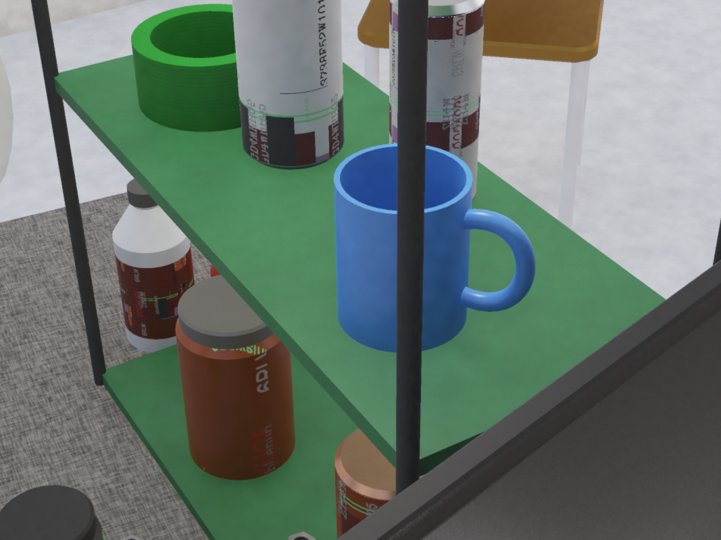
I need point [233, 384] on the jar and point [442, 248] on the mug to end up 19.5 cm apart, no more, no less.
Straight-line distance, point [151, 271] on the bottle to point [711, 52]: 254.9 cm.
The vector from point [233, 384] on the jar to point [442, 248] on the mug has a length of 32.9 cm.
